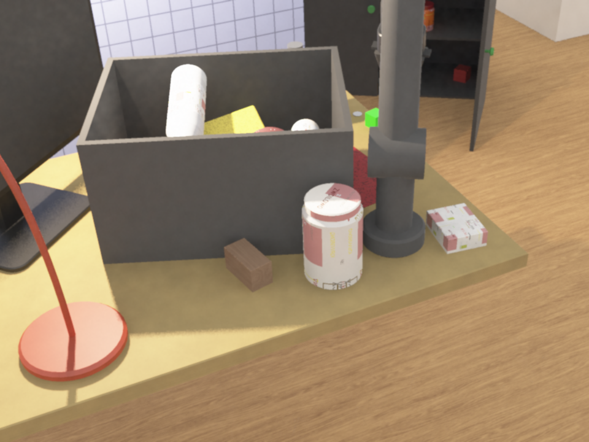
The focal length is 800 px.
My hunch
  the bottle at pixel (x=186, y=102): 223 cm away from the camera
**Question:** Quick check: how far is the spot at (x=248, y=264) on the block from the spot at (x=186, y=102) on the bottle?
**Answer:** 29.5 cm

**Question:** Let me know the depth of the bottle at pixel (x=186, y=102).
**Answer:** 129.2 cm

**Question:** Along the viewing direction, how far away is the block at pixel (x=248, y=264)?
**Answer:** 119.4 cm

